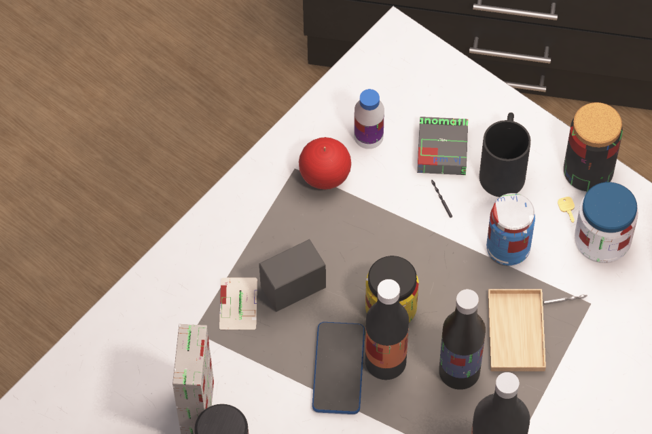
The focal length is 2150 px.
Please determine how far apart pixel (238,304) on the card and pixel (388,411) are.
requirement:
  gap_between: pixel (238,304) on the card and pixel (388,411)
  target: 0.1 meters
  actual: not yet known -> It comes to 0.28 meters.
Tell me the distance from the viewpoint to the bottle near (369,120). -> Roughly 3.23 meters from the viewpoint.
